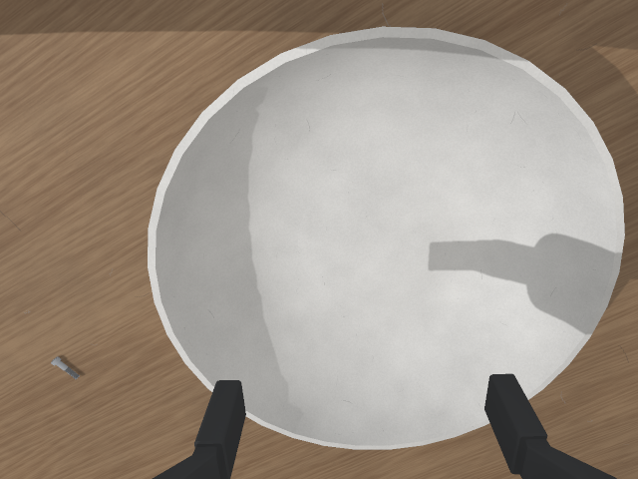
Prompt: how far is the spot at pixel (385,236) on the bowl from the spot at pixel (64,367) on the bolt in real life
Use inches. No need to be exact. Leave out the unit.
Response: 8

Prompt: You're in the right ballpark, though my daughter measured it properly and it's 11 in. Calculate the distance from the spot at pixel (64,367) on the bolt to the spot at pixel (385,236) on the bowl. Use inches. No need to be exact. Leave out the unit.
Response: 11

